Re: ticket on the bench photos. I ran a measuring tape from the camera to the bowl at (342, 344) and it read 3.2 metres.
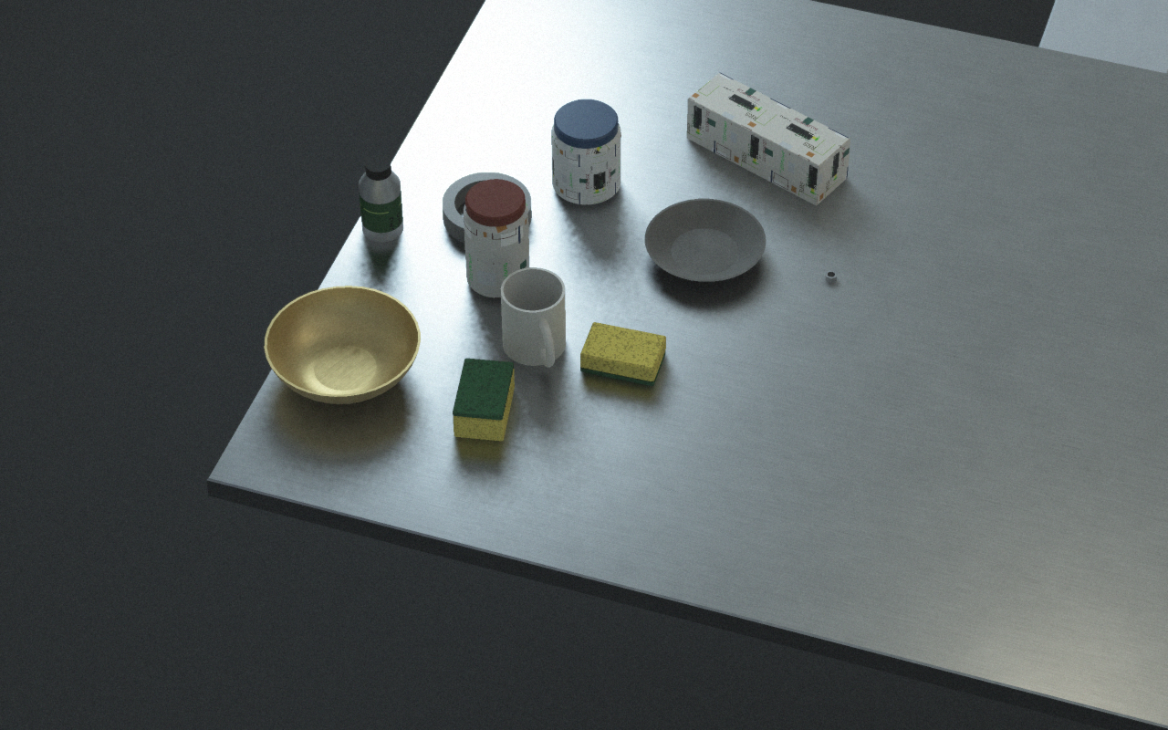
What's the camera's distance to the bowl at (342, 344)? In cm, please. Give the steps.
Depth ≈ 320.0 cm, as given
So the depth is 320.0 cm.
